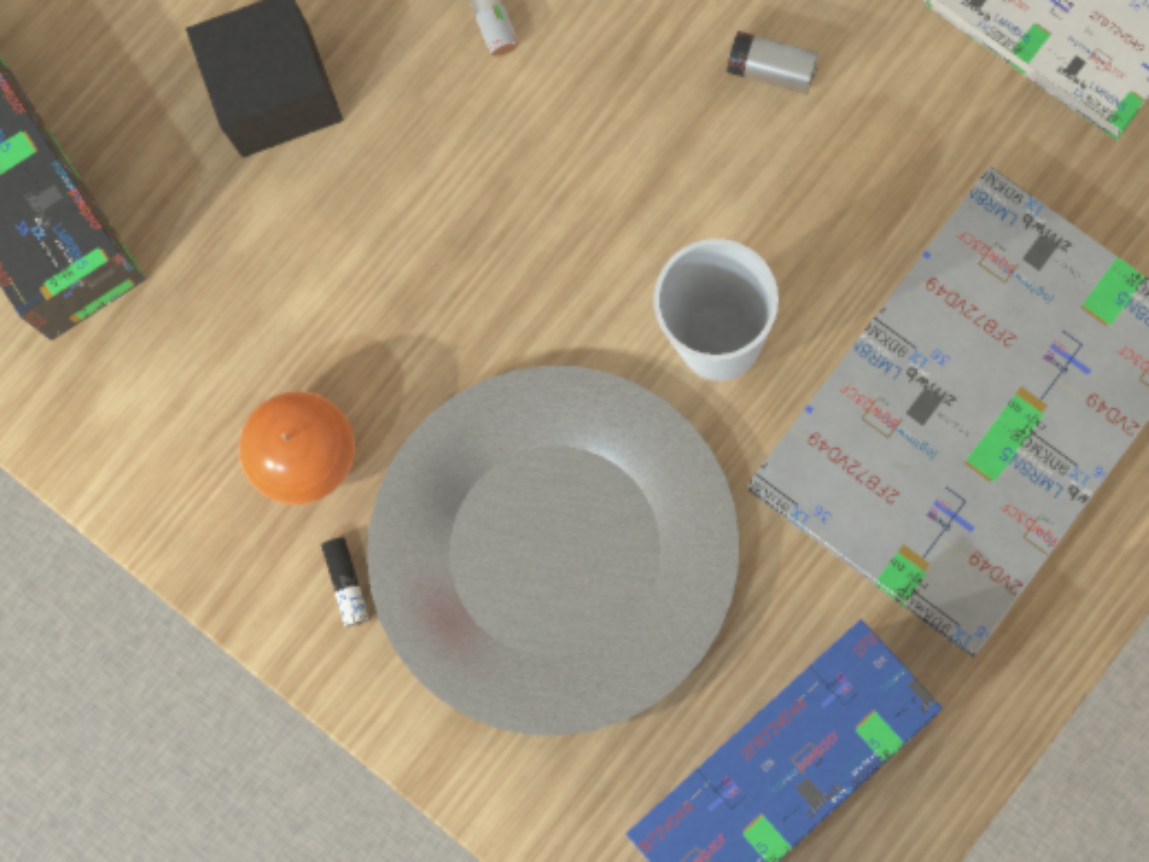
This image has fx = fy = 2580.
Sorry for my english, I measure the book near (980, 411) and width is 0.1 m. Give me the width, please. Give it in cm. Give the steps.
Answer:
True span = 10.0 cm (from the question)
Answer: 10.0 cm
